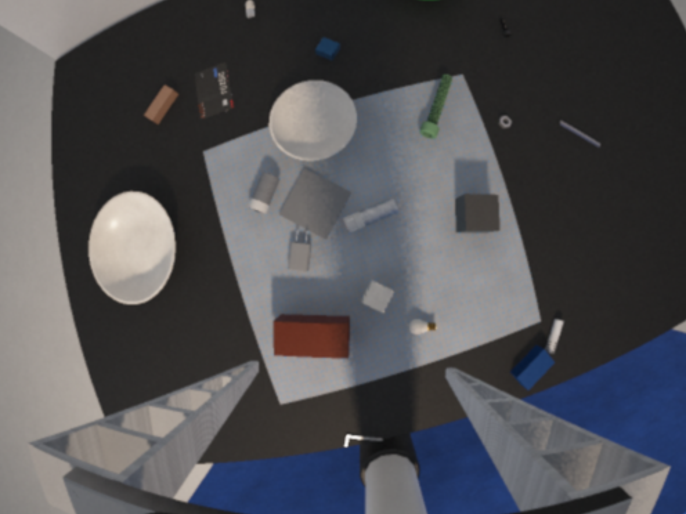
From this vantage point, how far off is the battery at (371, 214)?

450 mm

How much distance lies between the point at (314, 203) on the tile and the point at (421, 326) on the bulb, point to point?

213 mm

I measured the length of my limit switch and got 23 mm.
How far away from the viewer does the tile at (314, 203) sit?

468 mm

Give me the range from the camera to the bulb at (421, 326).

450 mm

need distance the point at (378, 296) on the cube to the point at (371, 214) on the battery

103 mm

